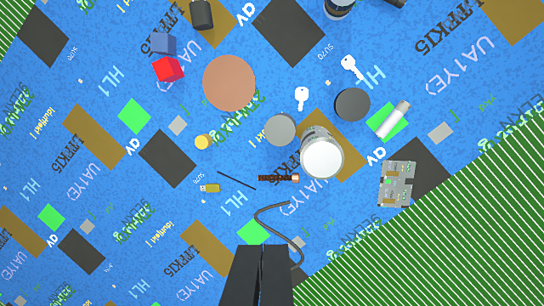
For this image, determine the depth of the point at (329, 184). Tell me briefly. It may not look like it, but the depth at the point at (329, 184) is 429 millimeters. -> The camera depth at the point at (329, 184) is 429 millimeters.
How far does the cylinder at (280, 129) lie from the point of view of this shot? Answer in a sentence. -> The camera sees the cylinder at (280, 129) at a depth of 363 millimeters.
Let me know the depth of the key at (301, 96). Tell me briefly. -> The key at (301, 96) is at a depth of 398 millimeters.
